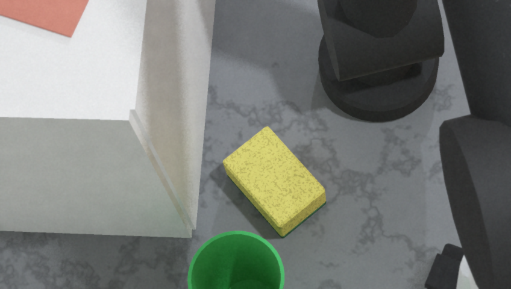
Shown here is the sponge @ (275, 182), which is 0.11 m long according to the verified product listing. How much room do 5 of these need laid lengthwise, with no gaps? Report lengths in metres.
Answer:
0.55 m
